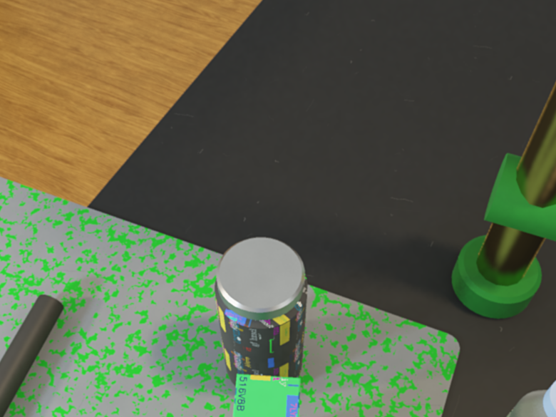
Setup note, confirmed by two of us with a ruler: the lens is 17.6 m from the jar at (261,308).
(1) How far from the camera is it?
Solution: That 17.6 m doesn't fit this picture. I'd estimate 17.6 inches.
